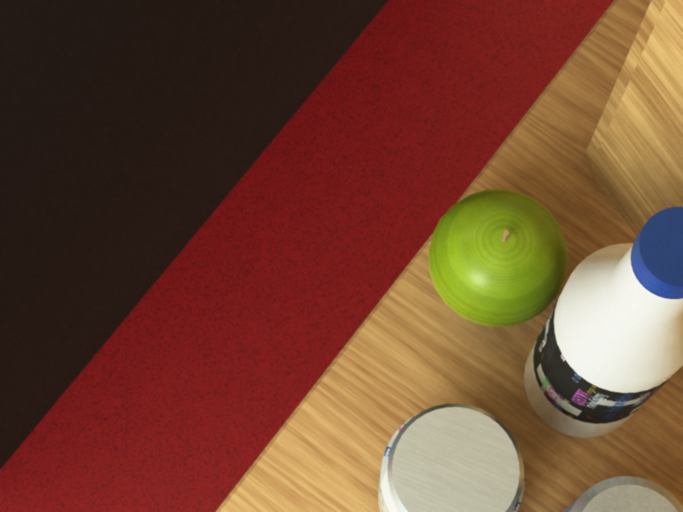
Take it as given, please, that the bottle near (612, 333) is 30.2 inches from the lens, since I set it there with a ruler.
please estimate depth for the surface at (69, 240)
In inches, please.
70.7
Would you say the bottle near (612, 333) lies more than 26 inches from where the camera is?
Yes.
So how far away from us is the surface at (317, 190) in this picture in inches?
89
